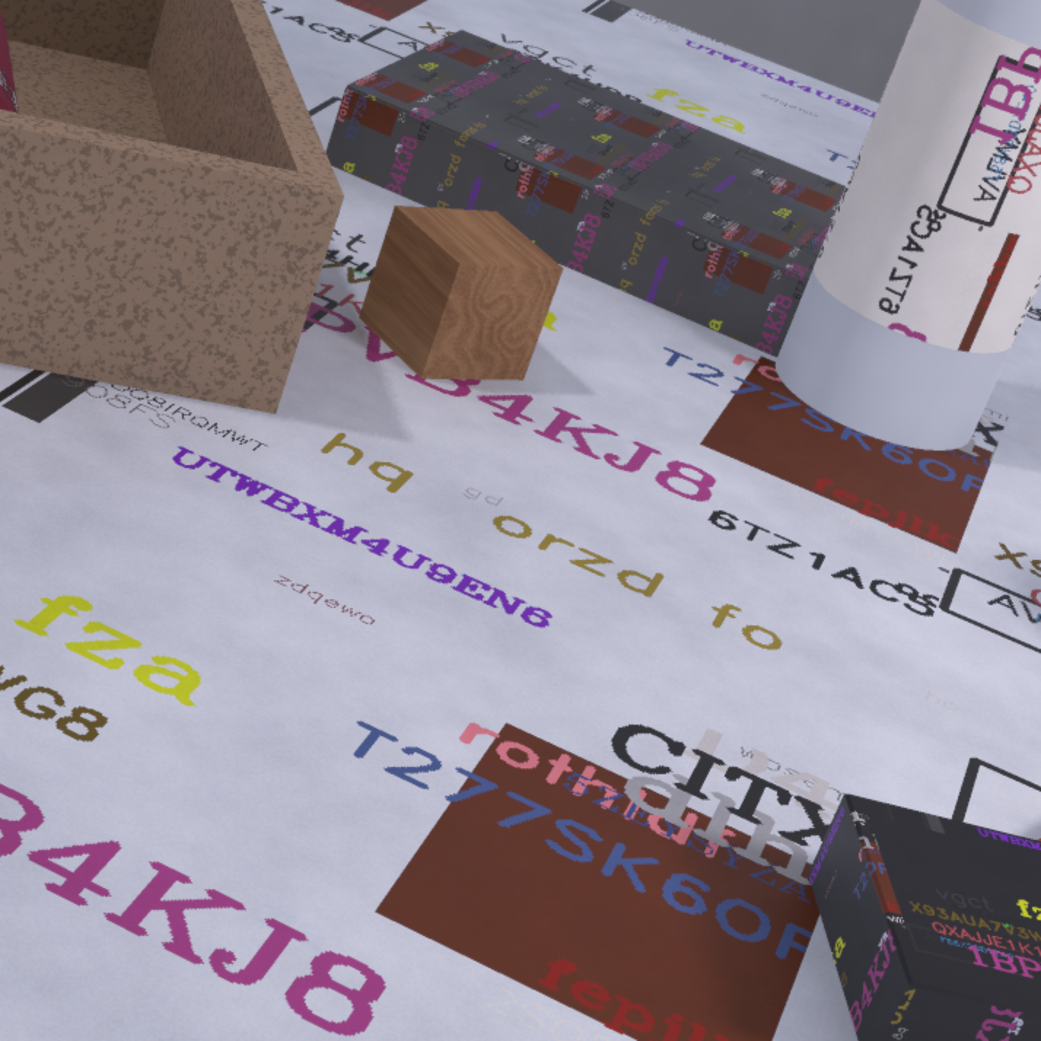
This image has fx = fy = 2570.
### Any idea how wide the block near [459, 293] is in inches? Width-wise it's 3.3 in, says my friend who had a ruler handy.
3.3 in.

